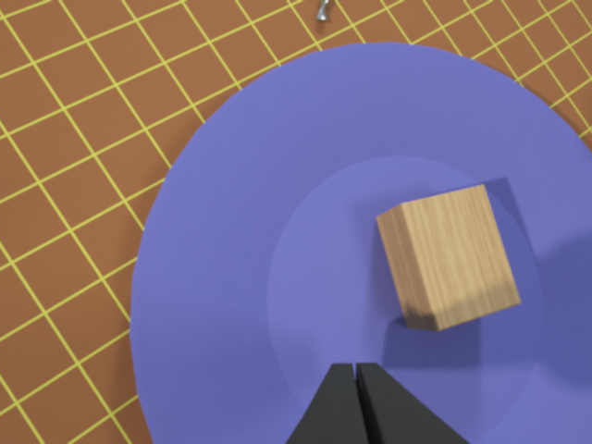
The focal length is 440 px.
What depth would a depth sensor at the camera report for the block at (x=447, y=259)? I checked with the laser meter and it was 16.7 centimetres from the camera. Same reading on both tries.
You said it's 16.7 centimetres.

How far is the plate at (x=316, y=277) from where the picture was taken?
It's 18.6 centimetres away.

